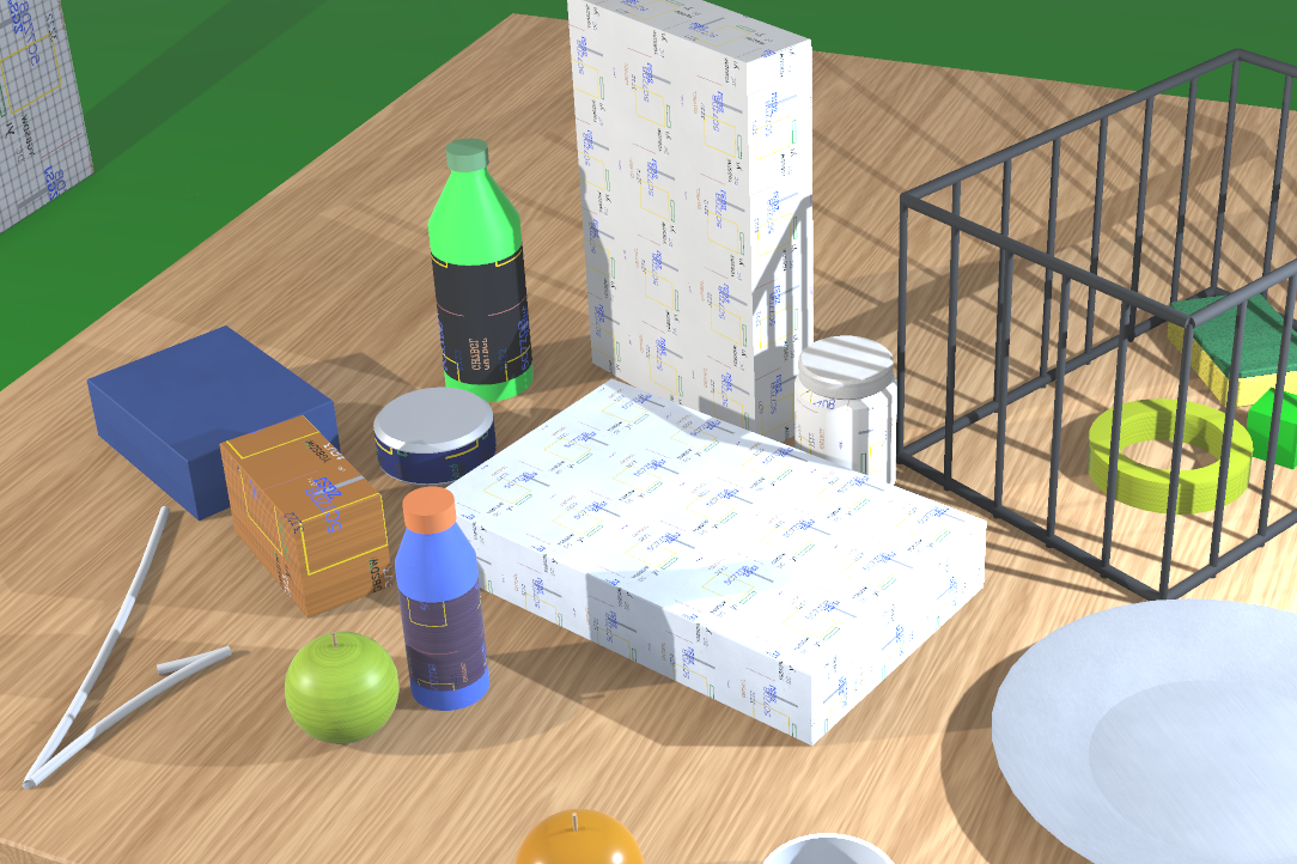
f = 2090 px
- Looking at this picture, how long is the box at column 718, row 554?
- 0.32 meters.
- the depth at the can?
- 1.46 meters.
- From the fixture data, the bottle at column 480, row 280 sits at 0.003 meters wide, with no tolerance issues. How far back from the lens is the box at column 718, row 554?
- 1.29 meters.
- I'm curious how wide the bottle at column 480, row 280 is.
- Roughly 0.07 meters. The 0.003 meters figure must have the wrong number or unit.
